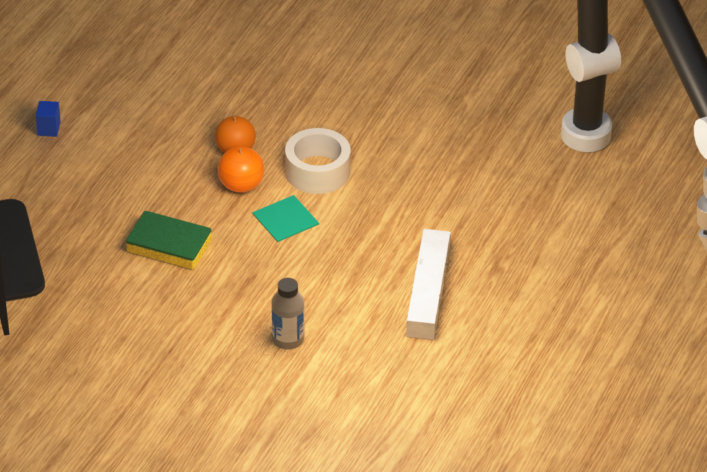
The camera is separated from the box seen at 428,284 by 409cm.
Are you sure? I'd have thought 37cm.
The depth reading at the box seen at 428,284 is 409cm.
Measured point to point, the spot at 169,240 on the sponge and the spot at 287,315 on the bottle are 29cm apart.
